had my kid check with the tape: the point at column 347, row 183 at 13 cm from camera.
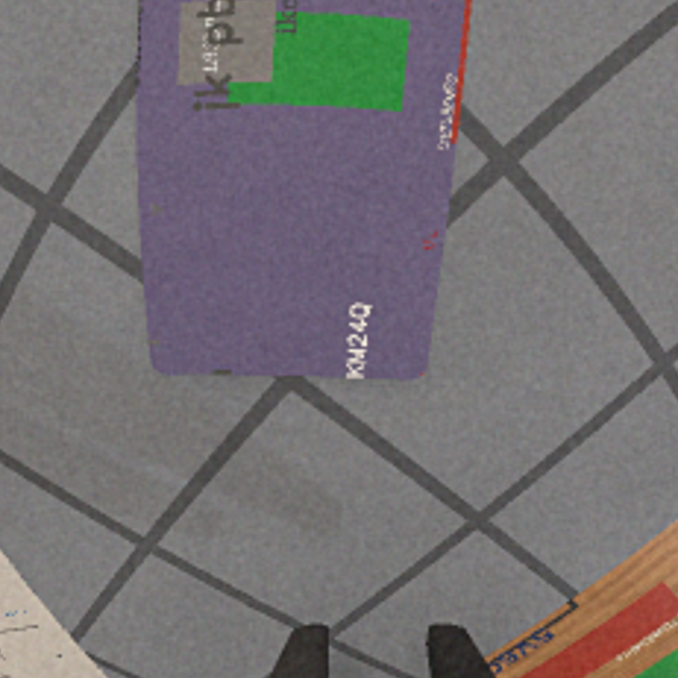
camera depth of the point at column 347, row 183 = 13 cm.
